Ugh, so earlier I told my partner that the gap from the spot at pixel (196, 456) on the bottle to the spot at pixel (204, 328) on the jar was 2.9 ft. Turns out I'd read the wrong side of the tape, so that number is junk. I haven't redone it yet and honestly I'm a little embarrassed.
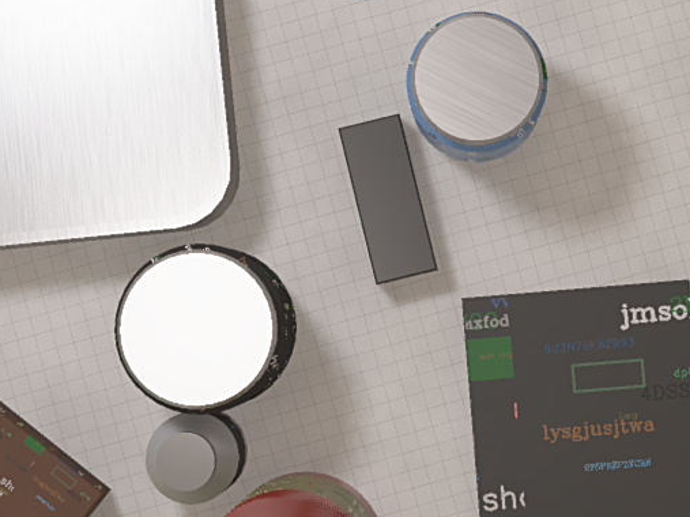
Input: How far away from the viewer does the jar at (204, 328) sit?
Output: The z-distance from the camera to the jar at (204, 328) is 4.8 ft.
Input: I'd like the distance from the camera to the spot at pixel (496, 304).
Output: Relative to the camera, the spot at pixel (496, 304) sits at a depth of 5.2 ft.
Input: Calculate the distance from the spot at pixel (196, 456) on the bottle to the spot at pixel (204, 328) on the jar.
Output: The 3D distance between the spot at pixel (196, 456) on the bottle and the spot at pixel (204, 328) on the jar comes to 0.2 ft.
